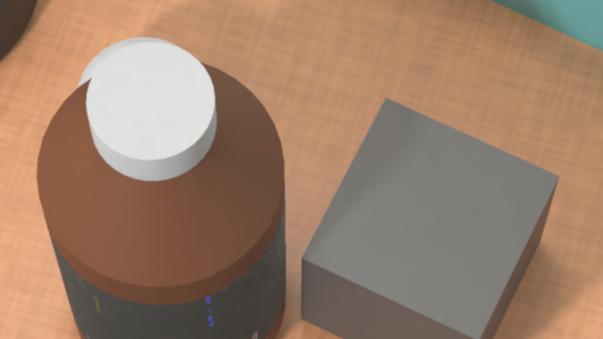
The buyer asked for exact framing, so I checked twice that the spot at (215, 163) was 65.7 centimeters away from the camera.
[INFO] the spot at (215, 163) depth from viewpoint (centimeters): 65.7
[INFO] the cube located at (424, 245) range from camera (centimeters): 73.5
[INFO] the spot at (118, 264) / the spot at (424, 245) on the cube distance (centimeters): 11.5
